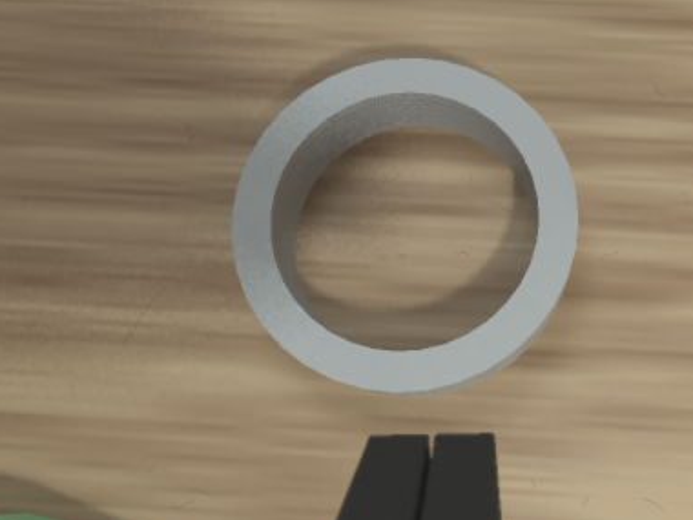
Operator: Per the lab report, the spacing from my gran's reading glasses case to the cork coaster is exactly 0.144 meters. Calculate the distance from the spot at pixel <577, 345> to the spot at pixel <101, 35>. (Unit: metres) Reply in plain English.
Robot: 0.19 meters or so.
